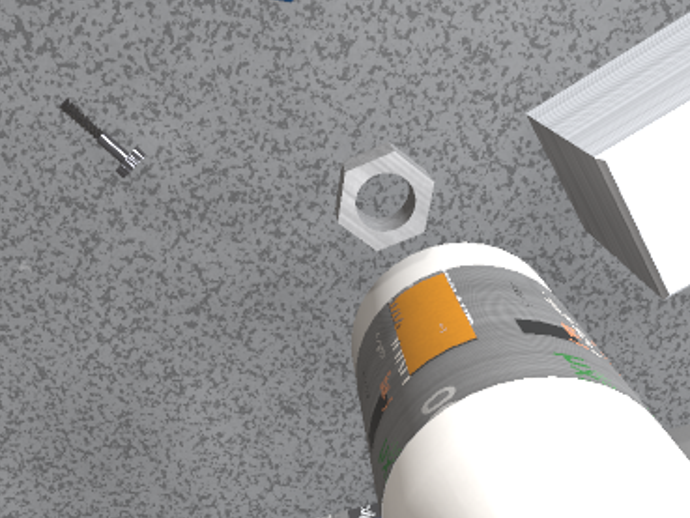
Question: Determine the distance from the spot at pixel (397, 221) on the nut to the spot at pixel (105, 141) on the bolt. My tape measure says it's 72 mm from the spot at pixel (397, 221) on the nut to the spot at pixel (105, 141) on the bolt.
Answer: 72 mm

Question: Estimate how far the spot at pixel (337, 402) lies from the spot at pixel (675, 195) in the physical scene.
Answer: approximately 105 mm

